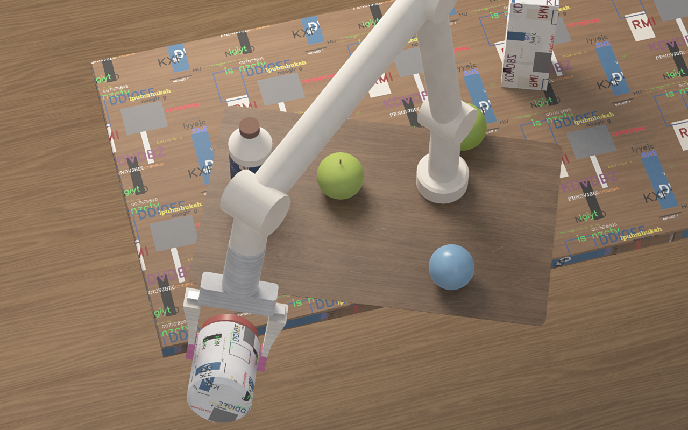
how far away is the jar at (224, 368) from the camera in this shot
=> The camera is 2.69 m from the jar at (224, 368).
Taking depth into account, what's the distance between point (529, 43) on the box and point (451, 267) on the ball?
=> roughly 0.39 m
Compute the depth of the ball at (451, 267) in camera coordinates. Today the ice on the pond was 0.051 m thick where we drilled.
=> The depth is 2.96 m.
